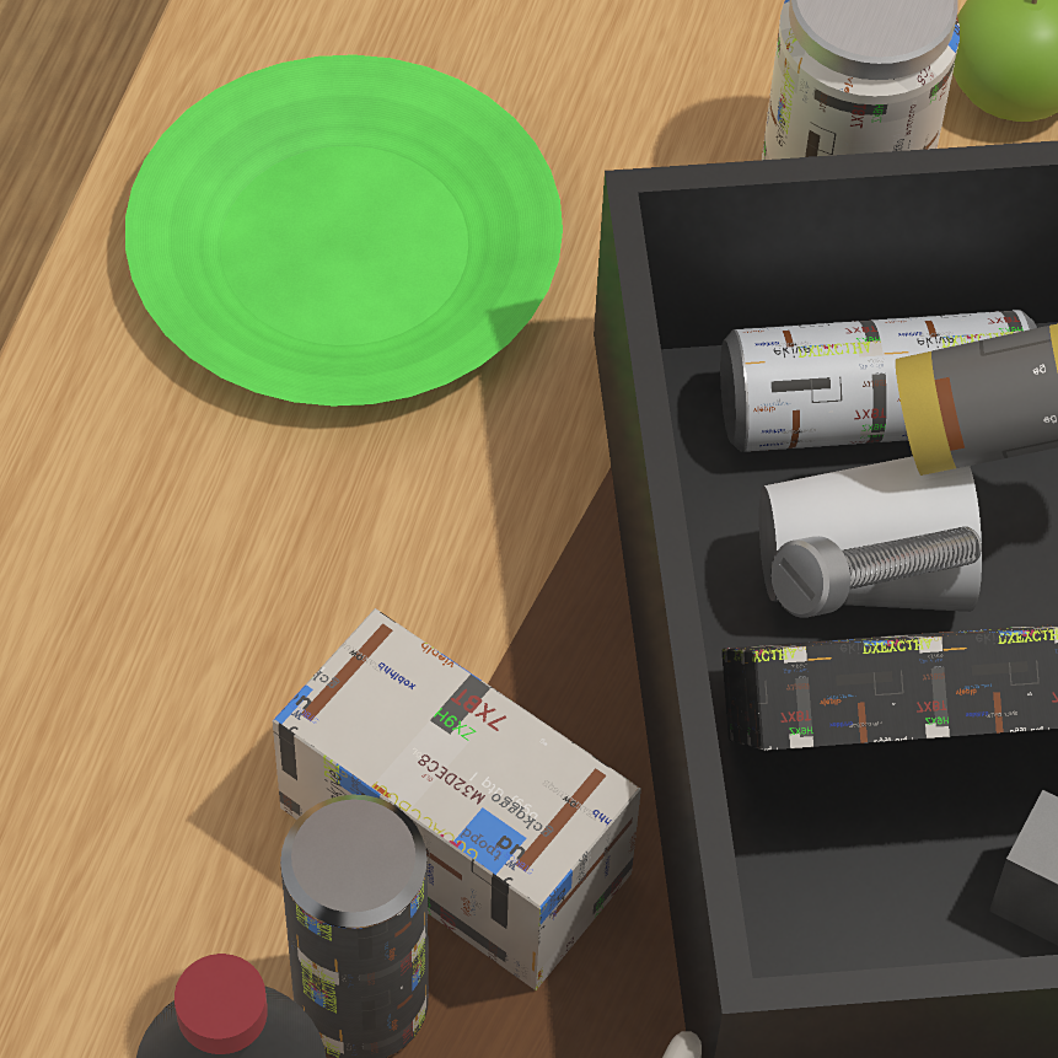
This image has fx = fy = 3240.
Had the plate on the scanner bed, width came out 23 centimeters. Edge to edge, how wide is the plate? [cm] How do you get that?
Real size = 23.0 cm (as stated)
Answer: 23.0 cm
